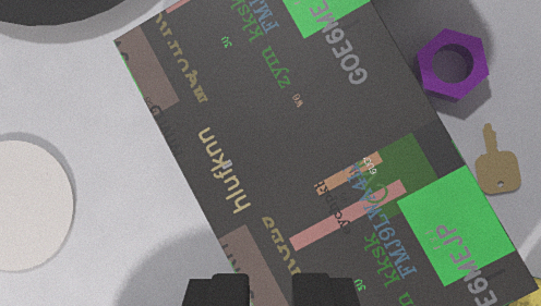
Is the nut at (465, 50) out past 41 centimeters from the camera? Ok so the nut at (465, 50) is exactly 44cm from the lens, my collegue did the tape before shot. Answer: Yes
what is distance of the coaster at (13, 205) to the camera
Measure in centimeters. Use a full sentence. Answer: The depth at the coaster at (13, 205) is 49.8 centimeters.
